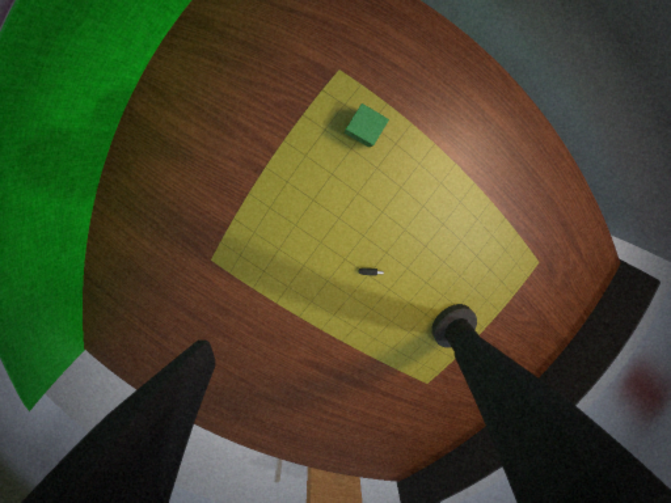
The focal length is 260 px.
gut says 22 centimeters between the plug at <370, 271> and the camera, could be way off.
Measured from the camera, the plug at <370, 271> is 39.6 centimeters away.
